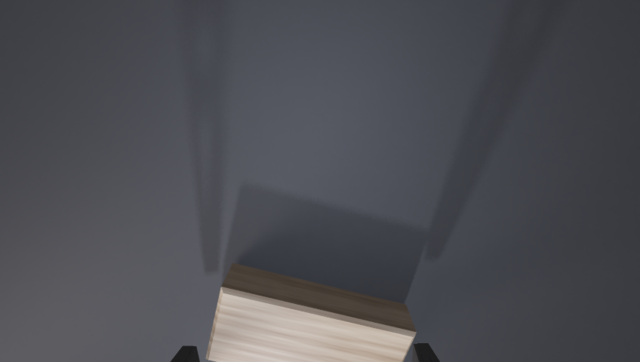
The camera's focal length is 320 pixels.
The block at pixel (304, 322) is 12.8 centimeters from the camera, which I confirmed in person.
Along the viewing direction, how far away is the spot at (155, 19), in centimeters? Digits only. 11.3
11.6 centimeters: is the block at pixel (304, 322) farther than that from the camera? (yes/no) Yes.
